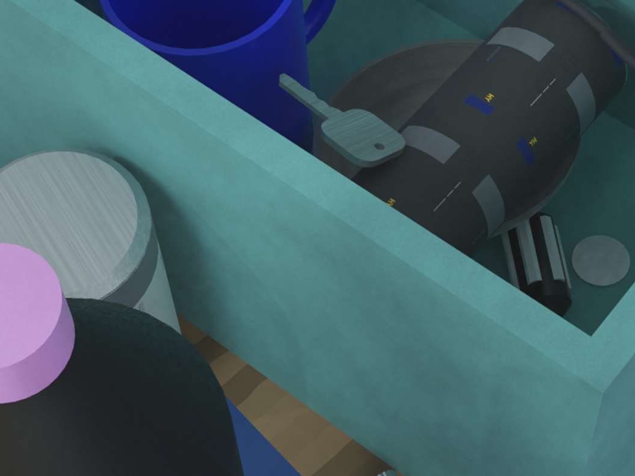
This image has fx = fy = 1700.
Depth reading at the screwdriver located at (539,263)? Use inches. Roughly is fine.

27 inches.

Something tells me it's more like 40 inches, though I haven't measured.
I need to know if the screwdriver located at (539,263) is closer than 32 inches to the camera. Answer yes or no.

Yes.

